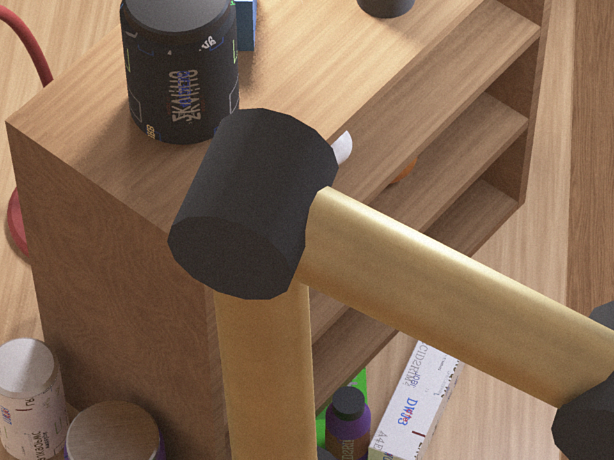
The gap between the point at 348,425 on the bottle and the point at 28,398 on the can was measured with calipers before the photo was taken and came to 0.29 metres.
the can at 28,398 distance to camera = 1.96 metres
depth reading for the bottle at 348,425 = 1.99 metres
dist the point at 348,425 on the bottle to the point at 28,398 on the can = 0.29 metres
